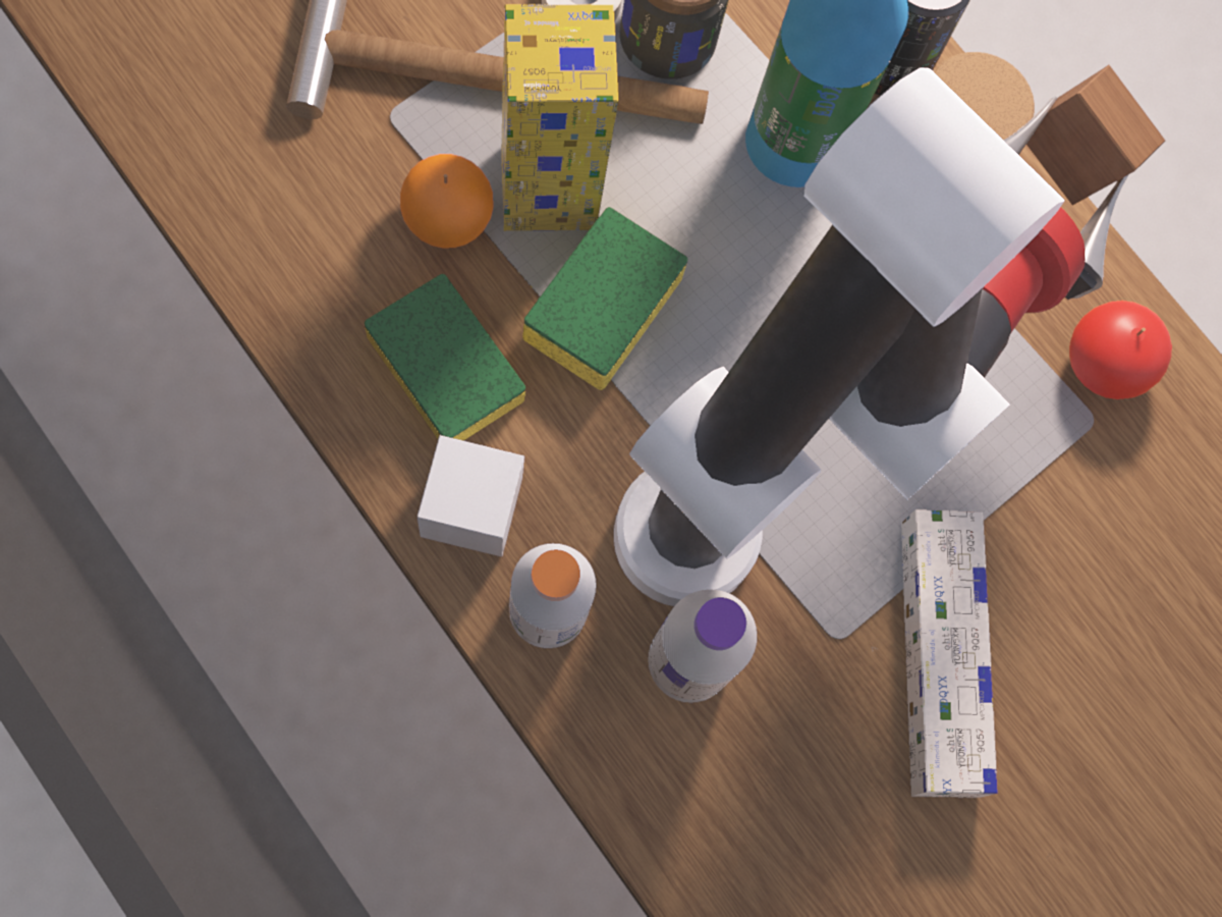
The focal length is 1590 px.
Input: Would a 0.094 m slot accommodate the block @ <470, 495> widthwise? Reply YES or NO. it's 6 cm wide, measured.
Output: YES
